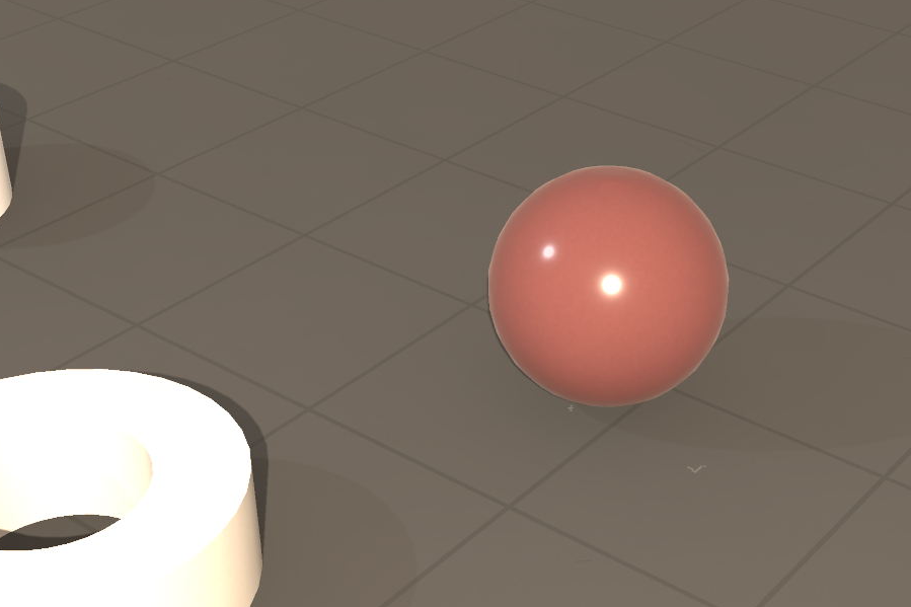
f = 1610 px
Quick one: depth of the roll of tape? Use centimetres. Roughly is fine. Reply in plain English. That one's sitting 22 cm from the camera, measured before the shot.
It's 22 cm away.
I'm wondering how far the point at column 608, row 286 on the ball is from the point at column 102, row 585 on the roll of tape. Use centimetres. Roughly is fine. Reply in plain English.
I get 9 cm.
